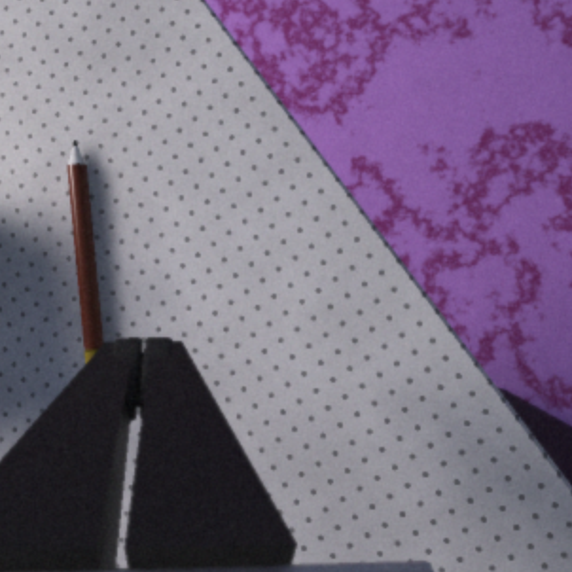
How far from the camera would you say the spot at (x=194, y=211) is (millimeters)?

192

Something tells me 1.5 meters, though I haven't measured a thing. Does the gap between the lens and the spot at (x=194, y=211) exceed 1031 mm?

no

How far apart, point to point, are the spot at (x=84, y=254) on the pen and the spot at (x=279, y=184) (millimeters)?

91

